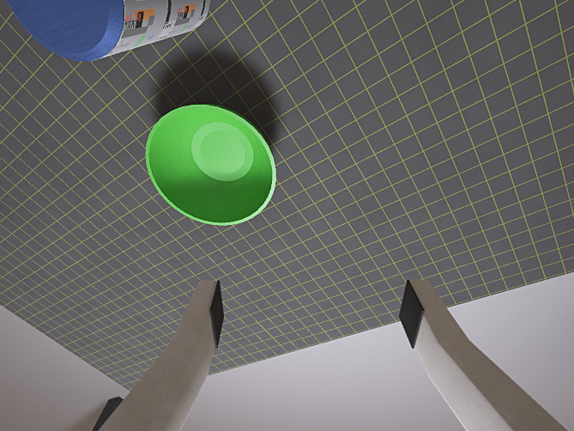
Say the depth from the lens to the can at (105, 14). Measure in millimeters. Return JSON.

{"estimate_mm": 133}

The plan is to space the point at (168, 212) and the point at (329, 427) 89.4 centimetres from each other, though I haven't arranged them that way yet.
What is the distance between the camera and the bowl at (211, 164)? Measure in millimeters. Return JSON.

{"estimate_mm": 315}

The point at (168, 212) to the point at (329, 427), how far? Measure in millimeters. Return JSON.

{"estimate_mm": 2273}

